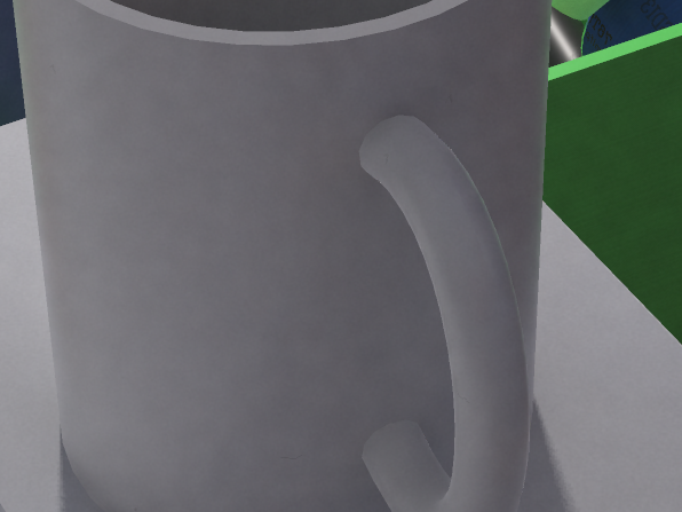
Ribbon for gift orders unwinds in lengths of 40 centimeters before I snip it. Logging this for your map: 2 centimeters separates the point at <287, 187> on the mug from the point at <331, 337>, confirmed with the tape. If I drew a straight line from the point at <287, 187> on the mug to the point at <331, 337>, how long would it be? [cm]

2

